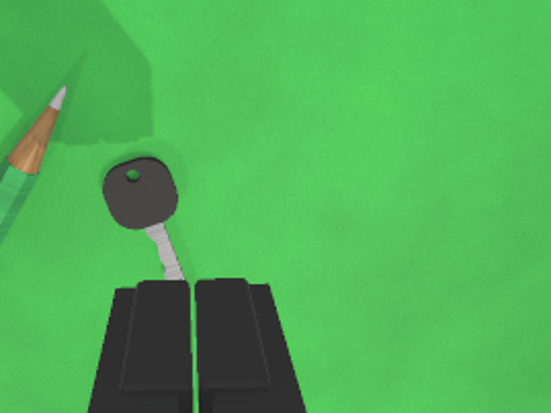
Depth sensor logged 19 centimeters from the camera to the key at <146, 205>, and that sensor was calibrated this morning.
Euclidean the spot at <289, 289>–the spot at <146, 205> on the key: 6.4 centimeters.
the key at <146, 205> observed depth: 19 centimeters.
